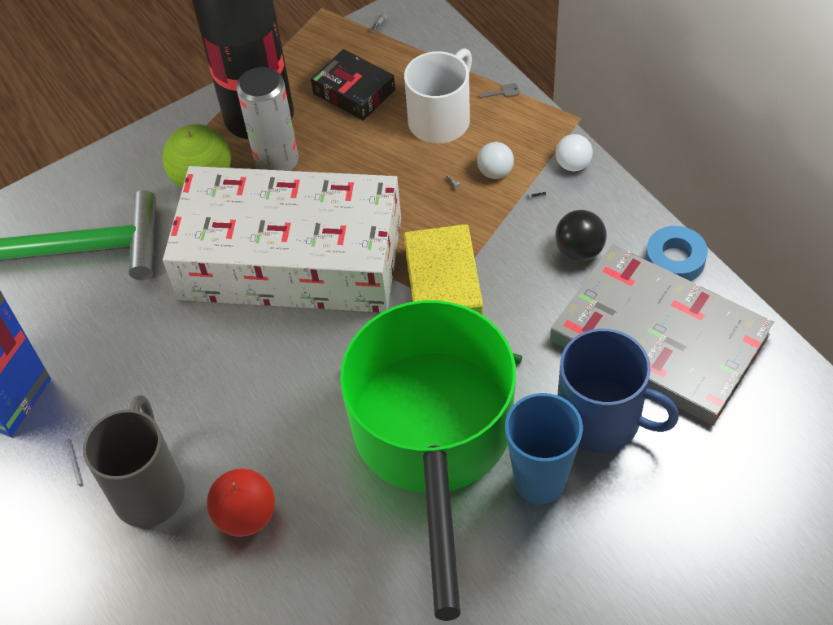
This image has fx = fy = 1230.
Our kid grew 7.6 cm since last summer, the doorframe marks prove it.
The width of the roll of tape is 7 cm.
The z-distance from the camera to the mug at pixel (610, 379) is 127 cm.
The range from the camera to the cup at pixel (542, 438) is 120 cm.
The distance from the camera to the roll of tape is 136 cm.
